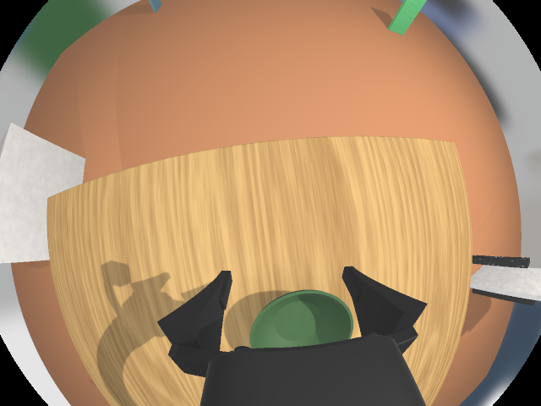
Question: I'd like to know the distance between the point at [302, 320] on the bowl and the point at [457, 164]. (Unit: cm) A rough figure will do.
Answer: 40 cm

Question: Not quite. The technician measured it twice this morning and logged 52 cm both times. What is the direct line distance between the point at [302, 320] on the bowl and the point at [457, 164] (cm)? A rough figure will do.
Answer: 52 cm

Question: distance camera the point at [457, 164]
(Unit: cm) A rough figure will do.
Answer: 30 cm

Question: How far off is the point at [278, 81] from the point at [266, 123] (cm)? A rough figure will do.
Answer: 46 cm

